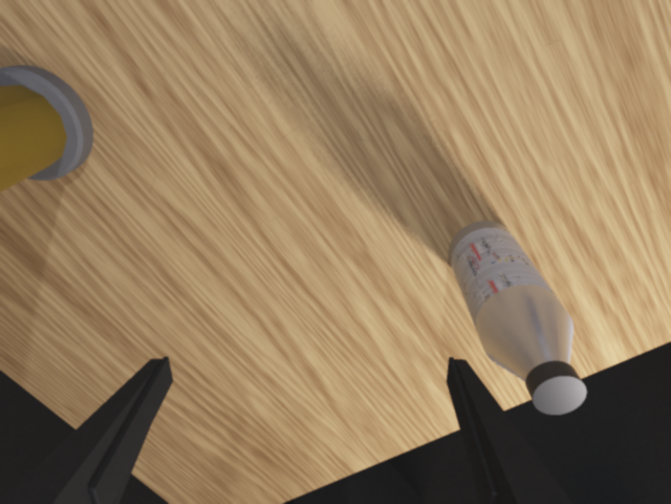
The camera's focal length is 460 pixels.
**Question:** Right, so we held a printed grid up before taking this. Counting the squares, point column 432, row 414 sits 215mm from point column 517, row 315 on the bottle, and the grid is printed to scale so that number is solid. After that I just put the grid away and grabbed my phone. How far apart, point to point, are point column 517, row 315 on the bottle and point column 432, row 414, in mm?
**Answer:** 215mm

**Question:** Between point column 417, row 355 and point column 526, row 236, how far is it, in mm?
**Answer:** 132mm

